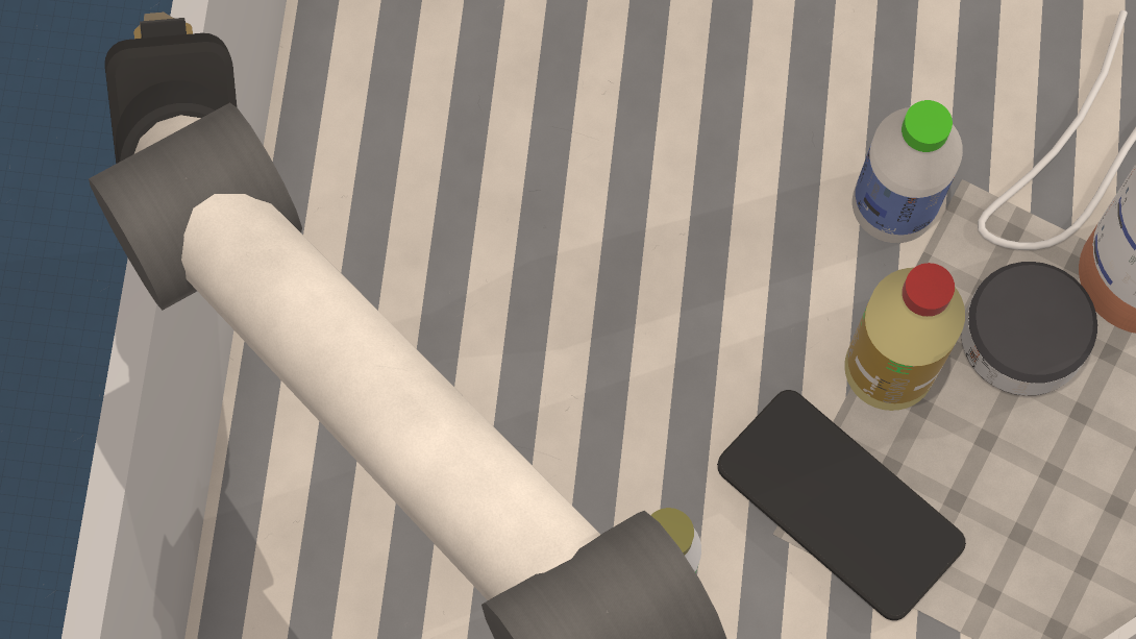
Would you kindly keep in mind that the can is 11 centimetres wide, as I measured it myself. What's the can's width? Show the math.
Physical size ≈ 11.0 cm, as given
No estimate is needed, so the answer is 11.0 cm.
